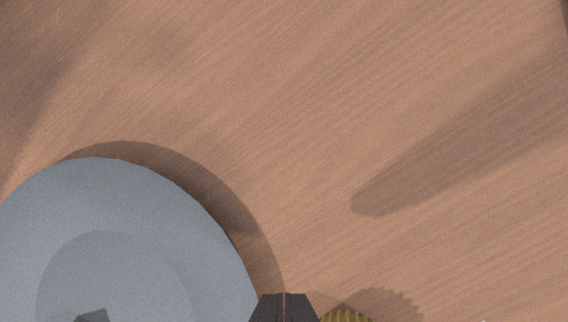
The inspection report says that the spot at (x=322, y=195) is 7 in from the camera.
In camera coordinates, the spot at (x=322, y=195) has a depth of 7 in.
